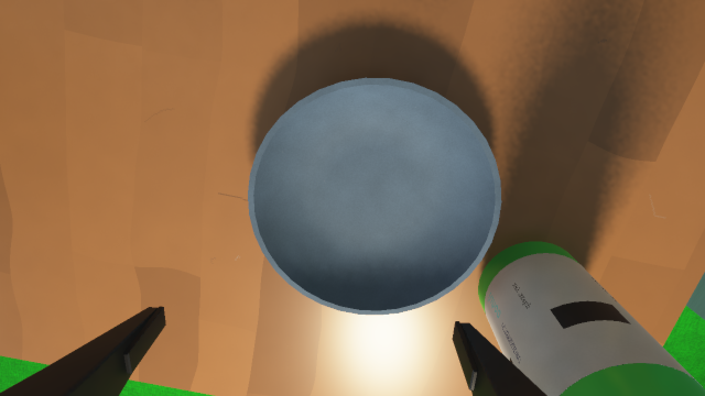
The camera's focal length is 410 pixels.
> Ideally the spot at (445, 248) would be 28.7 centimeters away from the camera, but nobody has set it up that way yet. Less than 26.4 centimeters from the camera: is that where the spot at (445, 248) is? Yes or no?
yes
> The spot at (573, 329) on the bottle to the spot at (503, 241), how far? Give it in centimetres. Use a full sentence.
Measured point to point, the spot at (573, 329) on the bottle and the spot at (503, 241) are 7.6 centimeters apart.
